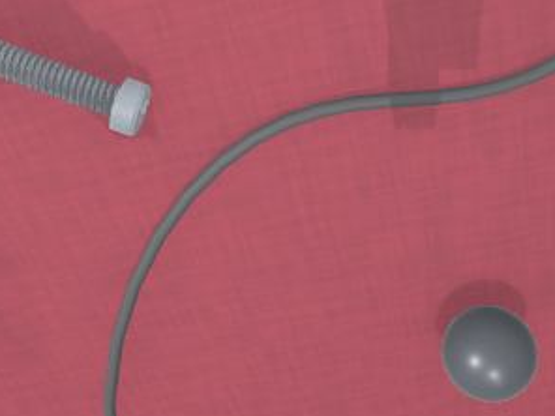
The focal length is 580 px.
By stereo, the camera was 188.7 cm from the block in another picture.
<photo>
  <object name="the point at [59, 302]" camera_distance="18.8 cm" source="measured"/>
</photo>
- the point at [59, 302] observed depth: 18.8 cm
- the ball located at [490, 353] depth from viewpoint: 15.7 cm
